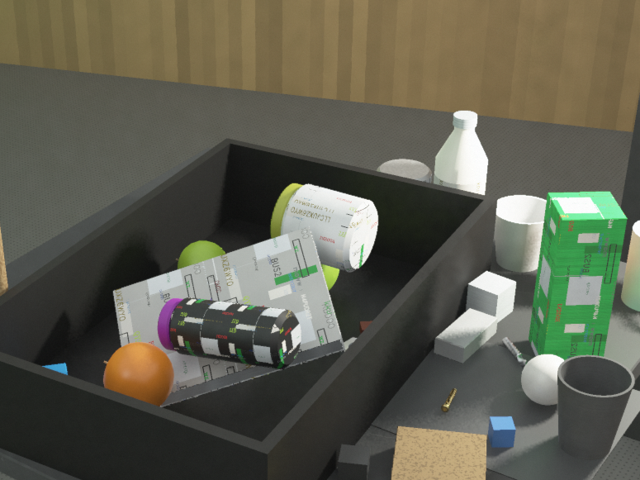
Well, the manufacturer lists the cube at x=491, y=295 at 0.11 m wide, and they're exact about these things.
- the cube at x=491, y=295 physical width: 0.11 m.
